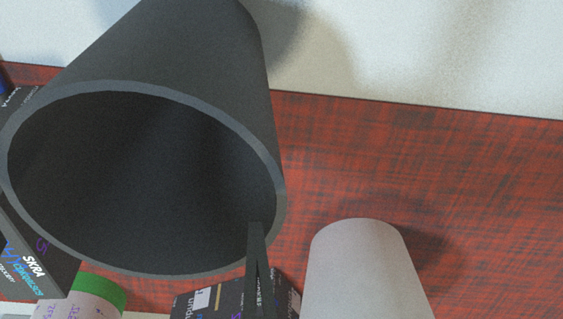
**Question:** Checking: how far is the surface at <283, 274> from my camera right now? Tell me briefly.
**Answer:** It's about 12.5 in away.

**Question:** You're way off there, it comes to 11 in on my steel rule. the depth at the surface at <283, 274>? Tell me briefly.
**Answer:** 11 in.

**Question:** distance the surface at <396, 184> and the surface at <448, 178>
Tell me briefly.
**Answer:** I get 1 in.

